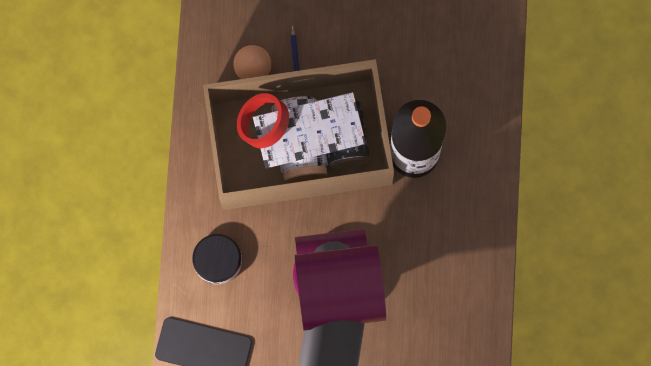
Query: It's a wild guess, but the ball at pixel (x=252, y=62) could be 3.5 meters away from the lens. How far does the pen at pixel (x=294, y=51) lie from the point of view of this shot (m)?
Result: I'd estimate 3.37 meters.
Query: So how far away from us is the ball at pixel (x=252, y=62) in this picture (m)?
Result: About 3.31 meters.
